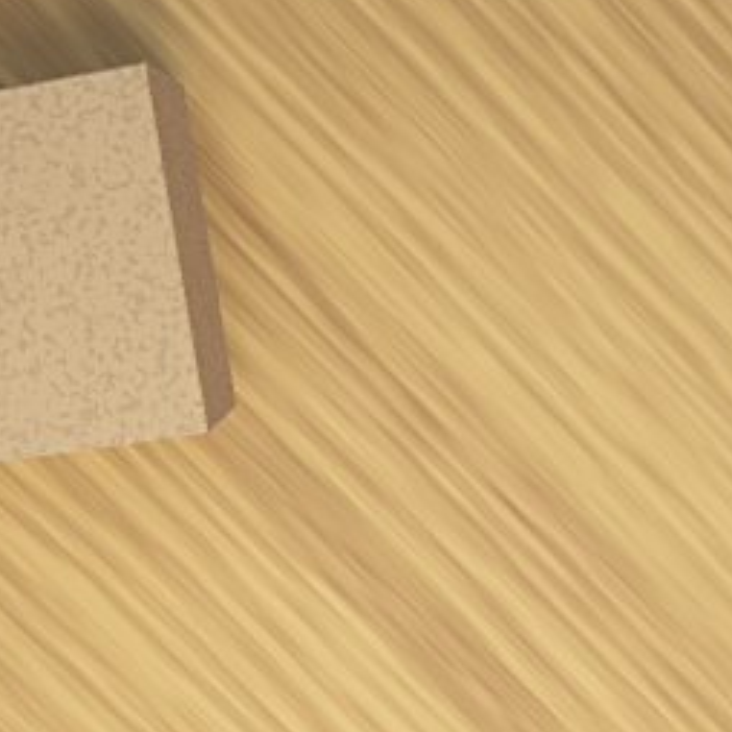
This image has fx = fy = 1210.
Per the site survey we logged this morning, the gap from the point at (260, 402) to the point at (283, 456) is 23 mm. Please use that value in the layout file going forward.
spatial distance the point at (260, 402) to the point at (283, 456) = 23 mm
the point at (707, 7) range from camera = 446 mm
